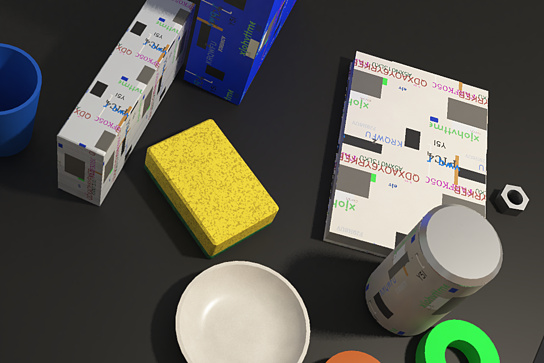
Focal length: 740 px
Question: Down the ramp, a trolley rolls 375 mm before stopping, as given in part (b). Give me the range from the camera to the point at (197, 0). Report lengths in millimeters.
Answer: 752 mm.

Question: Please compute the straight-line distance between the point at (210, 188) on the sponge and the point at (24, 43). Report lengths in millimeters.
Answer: 229 mm.

